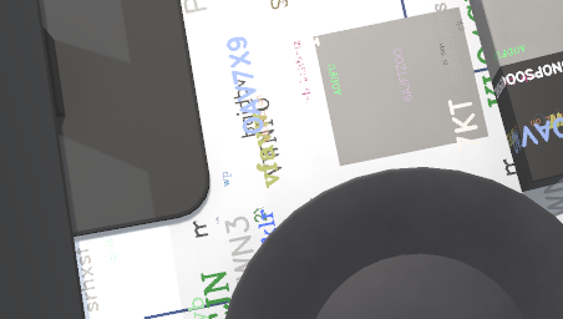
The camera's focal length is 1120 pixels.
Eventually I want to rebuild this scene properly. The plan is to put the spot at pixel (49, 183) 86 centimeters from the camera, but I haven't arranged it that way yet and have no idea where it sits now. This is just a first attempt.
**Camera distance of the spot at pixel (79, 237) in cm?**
76.3 centimeters.

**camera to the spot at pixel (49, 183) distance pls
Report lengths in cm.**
63.5 centimeters.

